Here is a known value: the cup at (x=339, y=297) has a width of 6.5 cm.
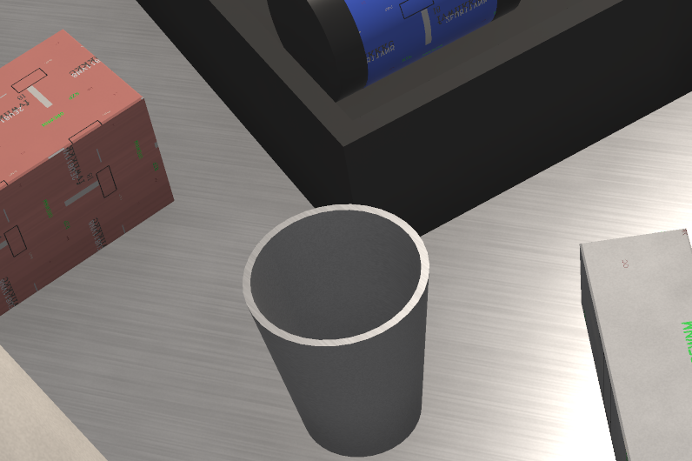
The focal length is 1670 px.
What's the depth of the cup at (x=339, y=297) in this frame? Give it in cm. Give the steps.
Actual size ~ 6.5 cm (given)
Endpoints: (256, 325), (425, 334)
Apparent size = sqrt((425 - 256)**2 + (334 - 325)**2) = 169 px
Distance = focal length * actual size / apparent size = 1670 * 6.5 / 169 = 64.2 cm
